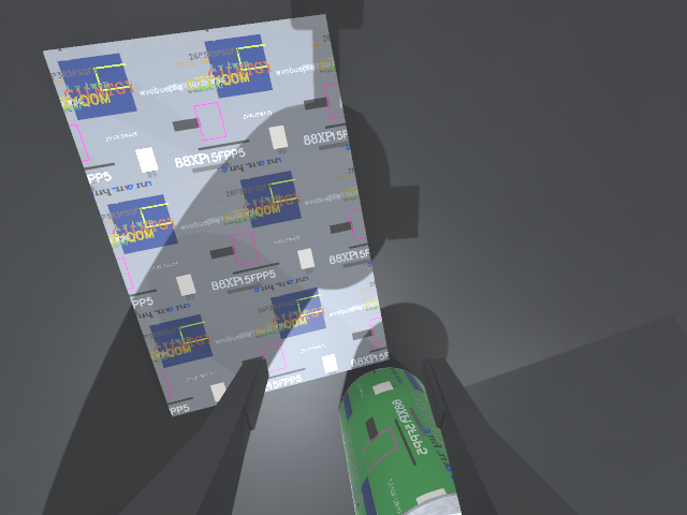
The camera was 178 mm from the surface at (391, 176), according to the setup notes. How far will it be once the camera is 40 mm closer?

Going by the figure you gave, it's 138 mm.

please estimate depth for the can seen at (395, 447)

It's 131 mm away.

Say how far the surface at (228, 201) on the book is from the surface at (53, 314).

It comes to 124 mm.

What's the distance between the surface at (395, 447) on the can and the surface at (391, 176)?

It comes to 149 mm.

